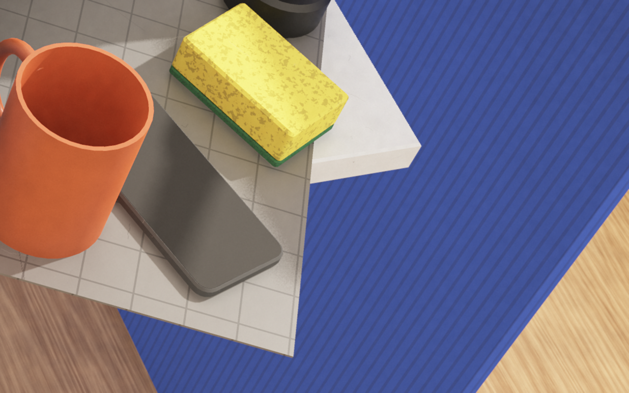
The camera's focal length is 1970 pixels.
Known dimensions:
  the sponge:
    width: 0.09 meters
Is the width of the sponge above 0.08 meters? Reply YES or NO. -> YES
